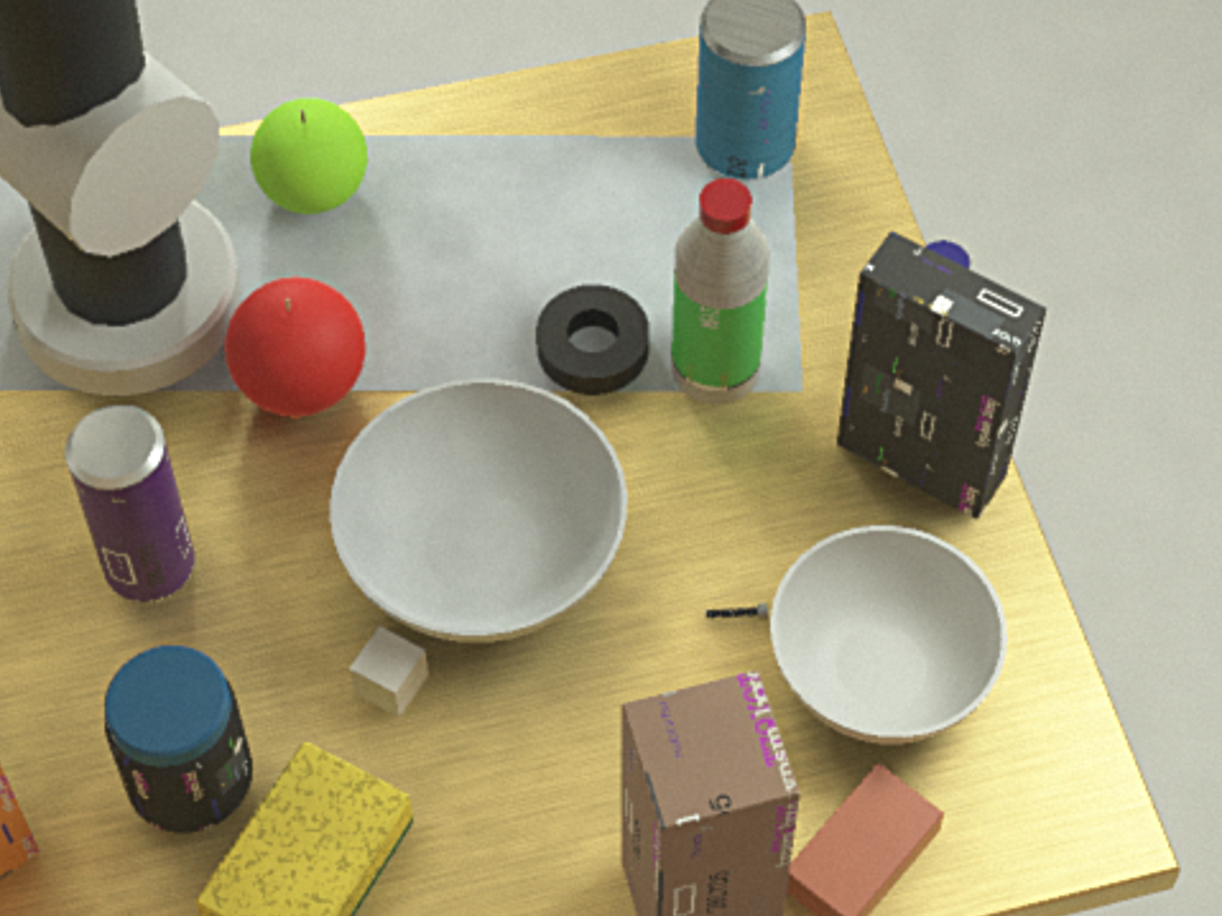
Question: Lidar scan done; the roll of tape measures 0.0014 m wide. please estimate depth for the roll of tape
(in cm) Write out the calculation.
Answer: 0.0014 m can't be right, so I'll go by the picture.
Actual span: about 6.8 cm
Endpoints: (537, 339), (649, 339)
Span in the image = 649 - 537 = 112 px
Focal length: about 2530 px
Distance = focal length * actual span / span in the image = 2530 * 6.8 / 112 = 153.6 cm
